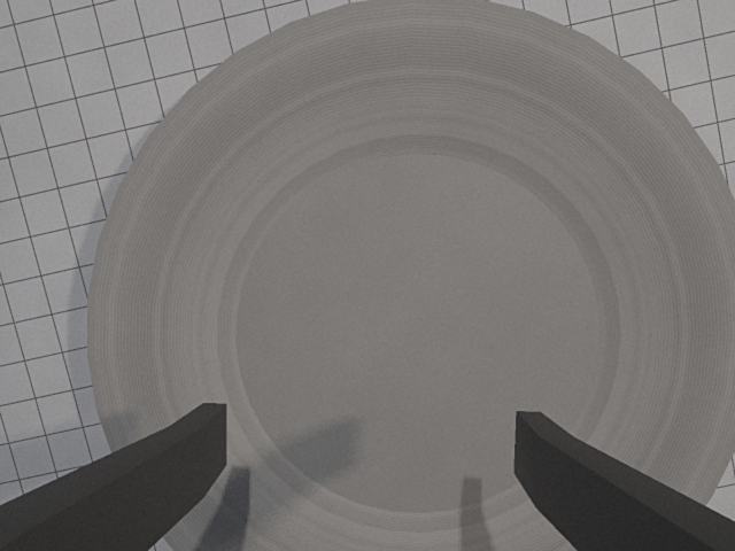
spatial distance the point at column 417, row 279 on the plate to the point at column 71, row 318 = 14.8 cm
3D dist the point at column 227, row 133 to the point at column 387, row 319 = 9.7 cm
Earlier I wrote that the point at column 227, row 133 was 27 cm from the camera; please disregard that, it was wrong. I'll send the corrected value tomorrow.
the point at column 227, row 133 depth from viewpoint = 16.8 cm
